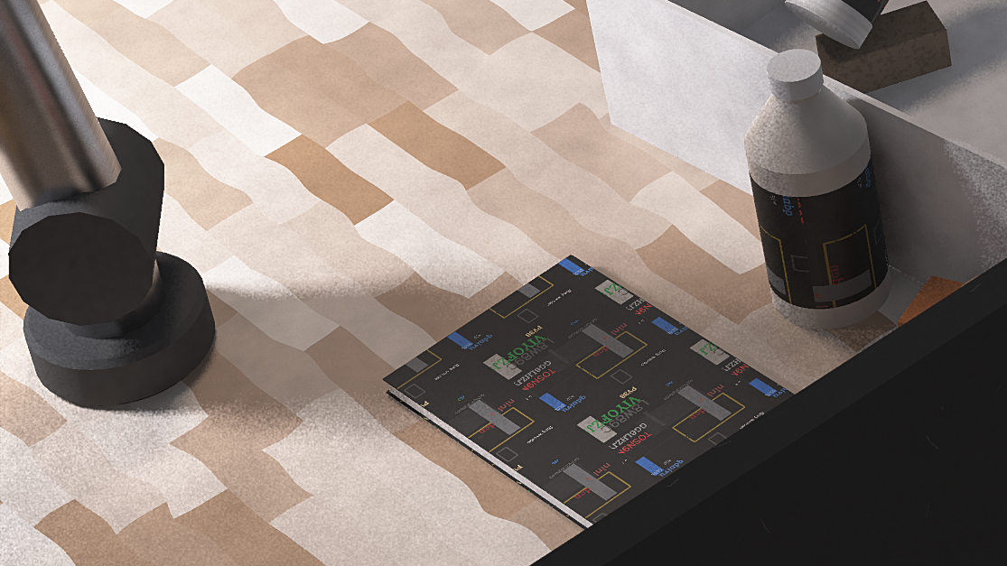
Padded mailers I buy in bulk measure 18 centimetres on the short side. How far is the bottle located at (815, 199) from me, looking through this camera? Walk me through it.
Physical size ≈ 6.8 cm
Edges: (754, 198), (874, 178)
Size in the image = sqrt((874 - 754)^2 + (198 - 178)^2) = 122 px
Focal length ≈ 4400 px
Distance from the camera = focal length * physical size / size in the image = 4400 * 6.8 / 122 = 245.2 cm
